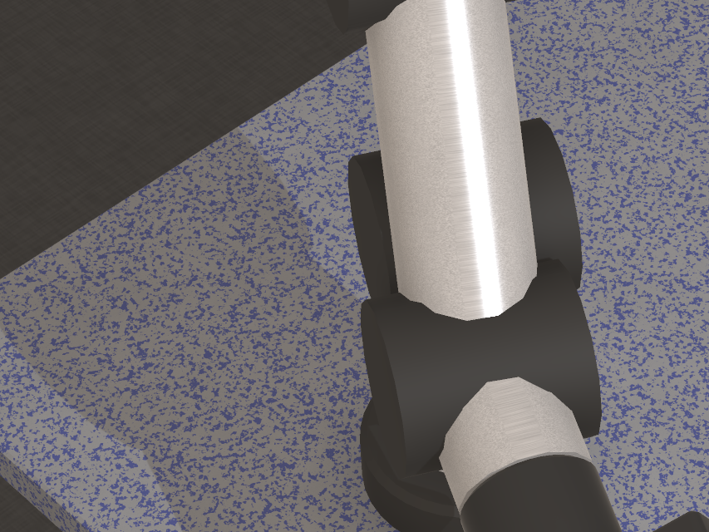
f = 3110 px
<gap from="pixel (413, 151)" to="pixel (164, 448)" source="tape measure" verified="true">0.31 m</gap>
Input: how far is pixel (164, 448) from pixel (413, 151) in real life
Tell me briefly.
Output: I'll go with the given 0.31 m.
